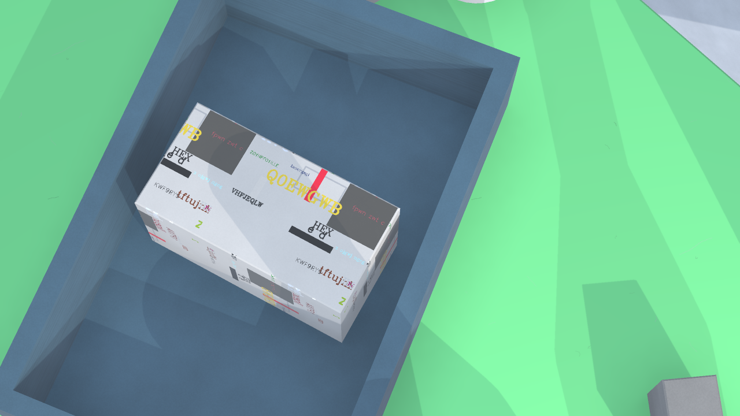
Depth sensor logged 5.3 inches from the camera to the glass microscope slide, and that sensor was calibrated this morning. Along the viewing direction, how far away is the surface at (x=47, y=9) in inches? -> The range from the camera to the surface at (x=47, y=9) is 37.3 inches.
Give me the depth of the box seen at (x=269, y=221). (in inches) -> The box seen at (x=269, y=221) is at a depth of 32.3 inches.
